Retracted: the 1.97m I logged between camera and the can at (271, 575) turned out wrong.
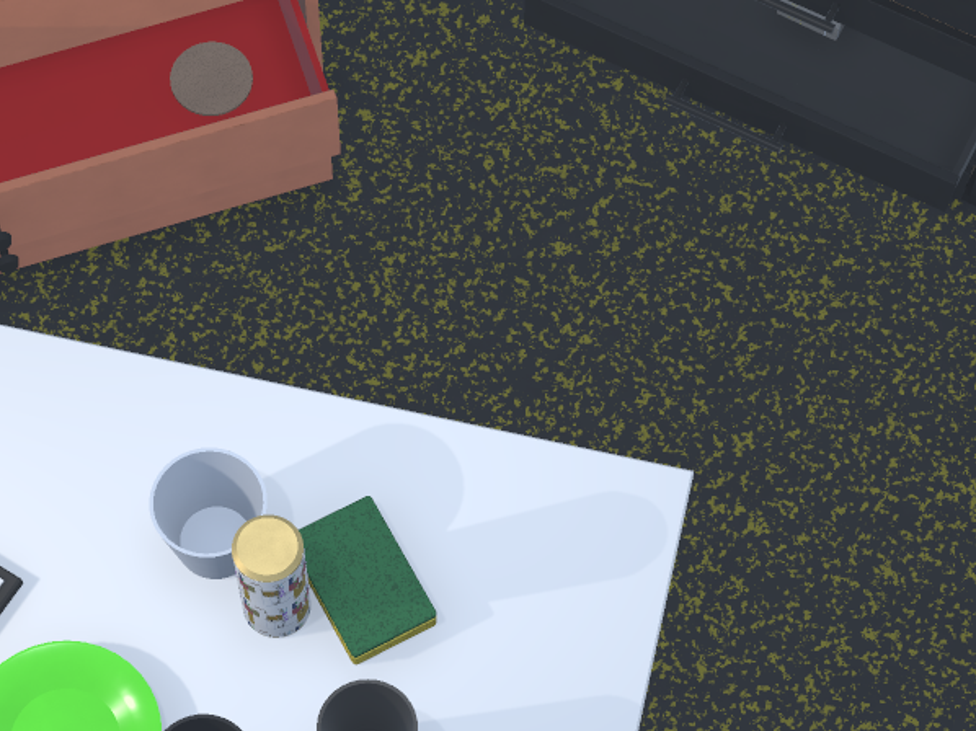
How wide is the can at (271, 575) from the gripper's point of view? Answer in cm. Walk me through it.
Depth ≈ 205.1 cm
Edges: (237, 581), (305, 571)
Apparent size = √((305 − 237)² + (581 − 571)²) = 69 px
Focal length ≈ 2790 px
True size = depth × apparent size / focal length = 205.1 × 69 / 2790 = 5.1 cm
